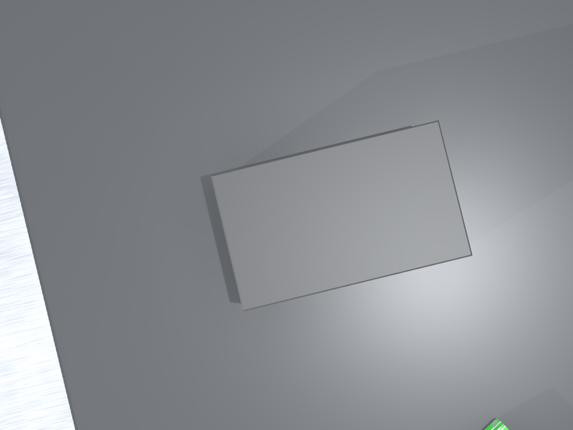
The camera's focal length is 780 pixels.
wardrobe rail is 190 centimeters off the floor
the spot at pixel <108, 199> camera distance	43.9 centimeters
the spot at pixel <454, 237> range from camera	39.2 centimeters
